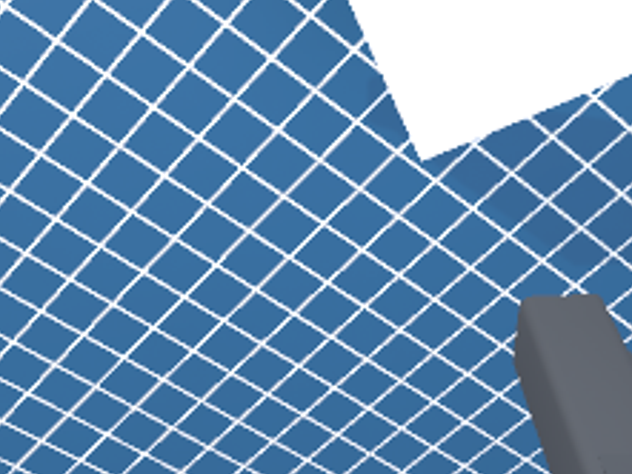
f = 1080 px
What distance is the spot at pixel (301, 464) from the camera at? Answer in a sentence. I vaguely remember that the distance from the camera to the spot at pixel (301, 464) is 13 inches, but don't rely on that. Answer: It's roughly 13.6 inches from the lens.
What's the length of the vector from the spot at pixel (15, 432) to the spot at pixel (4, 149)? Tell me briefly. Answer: roughly 3.9 inches
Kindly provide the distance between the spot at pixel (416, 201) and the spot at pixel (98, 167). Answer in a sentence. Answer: I'd say 3.3 inches.
